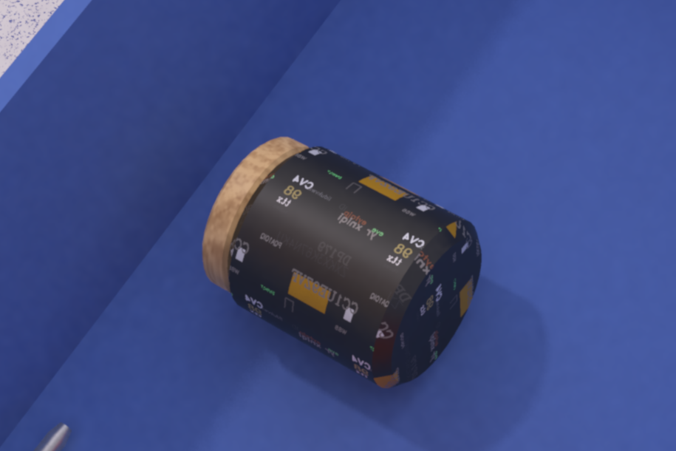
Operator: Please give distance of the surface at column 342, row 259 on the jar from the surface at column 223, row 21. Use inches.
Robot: About 5.8 inches.
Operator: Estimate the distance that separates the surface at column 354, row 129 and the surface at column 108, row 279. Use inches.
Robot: Roughly 5.7 inches in a straight line.
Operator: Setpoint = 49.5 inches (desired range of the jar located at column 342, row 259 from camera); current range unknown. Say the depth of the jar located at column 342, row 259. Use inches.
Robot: Roughly 29.9 inches.
